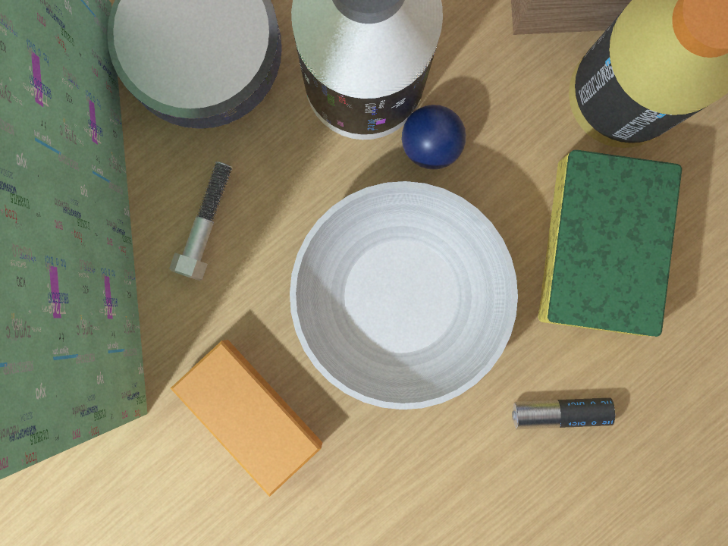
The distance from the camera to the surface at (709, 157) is 52.9cm.
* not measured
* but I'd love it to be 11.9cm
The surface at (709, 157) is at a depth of 52.9cm.
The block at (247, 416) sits 49.3cm from the camera.
